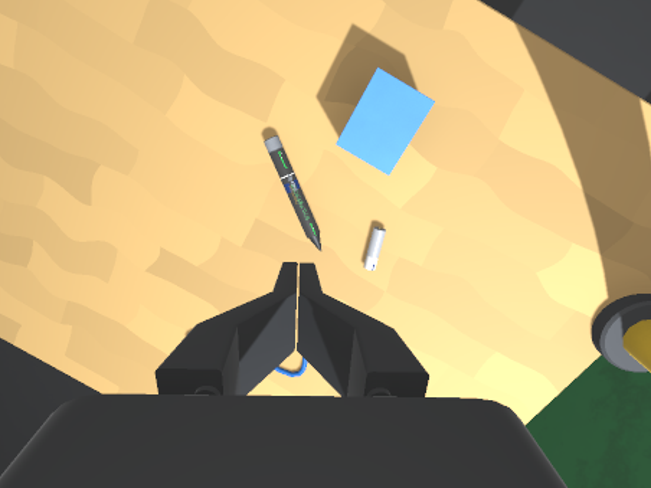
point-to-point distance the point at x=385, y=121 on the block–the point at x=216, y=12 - 21.7 centimeters
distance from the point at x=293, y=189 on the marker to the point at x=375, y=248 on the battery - 11.4 centimeters
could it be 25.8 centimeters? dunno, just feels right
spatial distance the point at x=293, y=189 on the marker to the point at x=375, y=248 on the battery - 11.4 centimeters
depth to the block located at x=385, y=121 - 30.5 centimeters
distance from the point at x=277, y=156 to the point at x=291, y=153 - 2.1 centimeters
